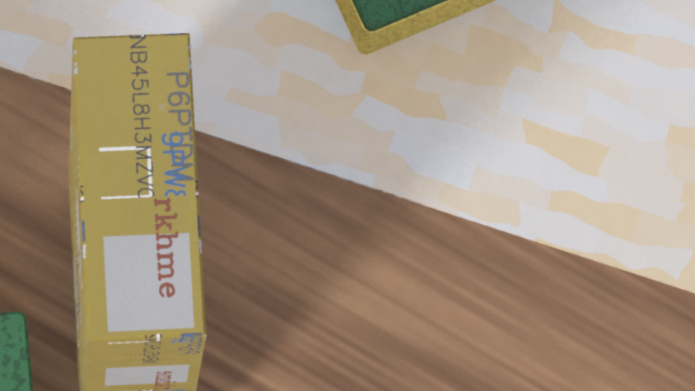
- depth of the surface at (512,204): 5.2ft
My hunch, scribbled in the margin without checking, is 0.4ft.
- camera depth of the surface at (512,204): 5.2ft
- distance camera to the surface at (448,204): 5.2ft
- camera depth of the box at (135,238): 4.5ft
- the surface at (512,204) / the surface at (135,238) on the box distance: 0.7ft
